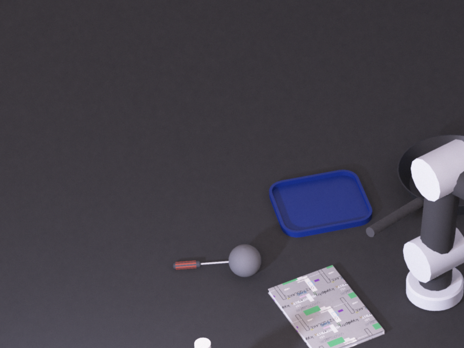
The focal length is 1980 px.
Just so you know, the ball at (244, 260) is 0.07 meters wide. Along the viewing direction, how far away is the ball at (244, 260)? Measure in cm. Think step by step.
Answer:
Actual size = 7.0 cm (as stated)
Edges: (233, 272), (256, 249)
Size in the image = √((256 − 233)² + (272 − 249)²) = 33 px
Depth = focal length × actual size / size in the image = 1980 × 7.0 / 33 = 420.0 cm
